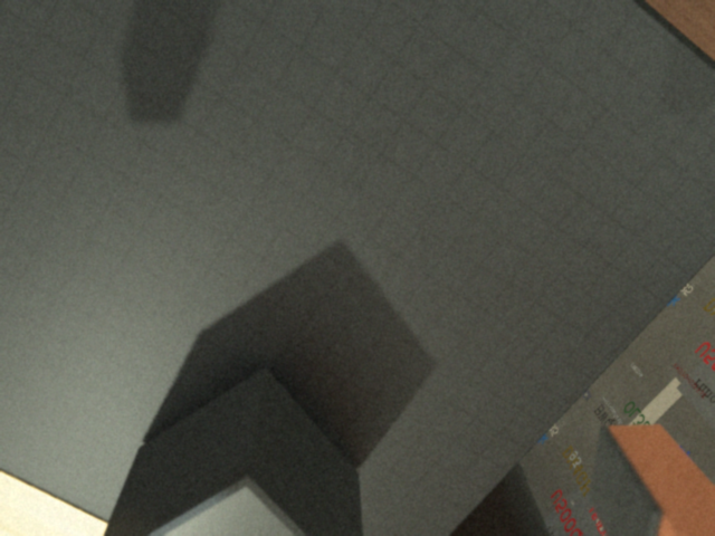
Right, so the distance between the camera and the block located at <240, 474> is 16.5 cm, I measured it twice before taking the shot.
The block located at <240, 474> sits 16.5 cm from the camera.
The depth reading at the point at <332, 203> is 19 cm.
